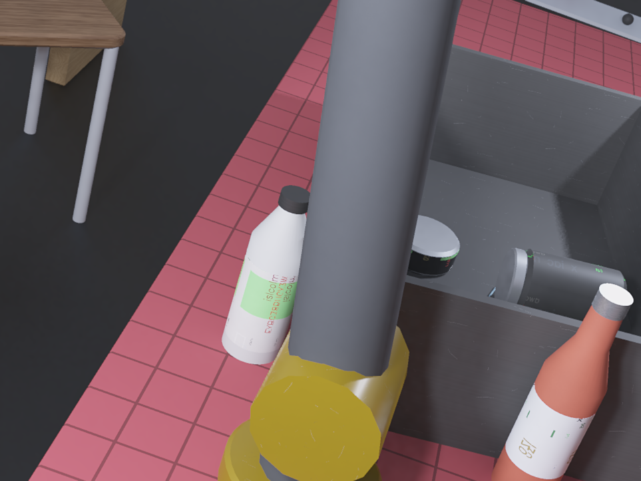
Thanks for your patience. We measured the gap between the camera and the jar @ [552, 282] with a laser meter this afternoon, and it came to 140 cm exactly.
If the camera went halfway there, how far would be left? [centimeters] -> 70 cm
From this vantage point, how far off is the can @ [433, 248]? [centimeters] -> 148.2 cm
